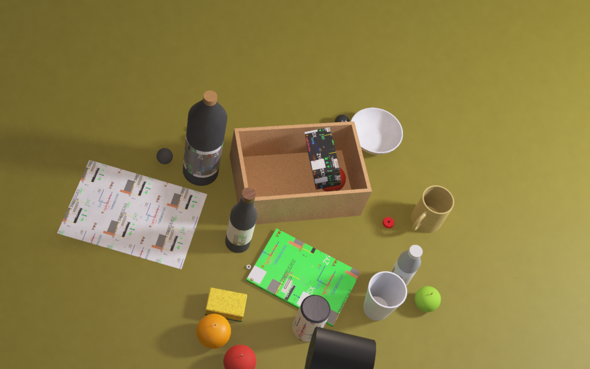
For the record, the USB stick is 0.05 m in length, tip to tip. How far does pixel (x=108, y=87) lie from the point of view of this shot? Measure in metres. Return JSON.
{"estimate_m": 2.24}
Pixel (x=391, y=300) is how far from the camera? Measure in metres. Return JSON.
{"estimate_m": 2.03}
